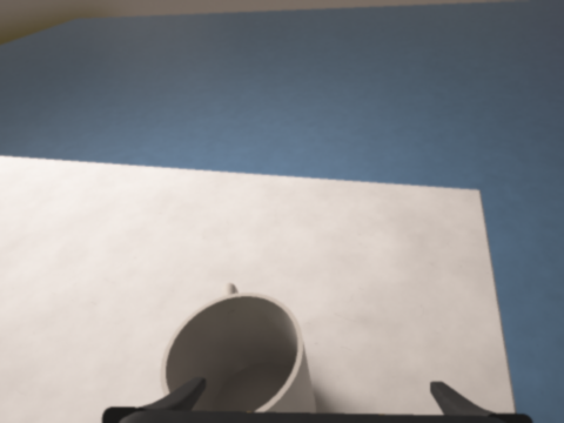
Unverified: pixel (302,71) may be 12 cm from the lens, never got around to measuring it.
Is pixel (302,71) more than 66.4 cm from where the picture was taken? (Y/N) Y
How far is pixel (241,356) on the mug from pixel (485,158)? Approx. 157.5 cm
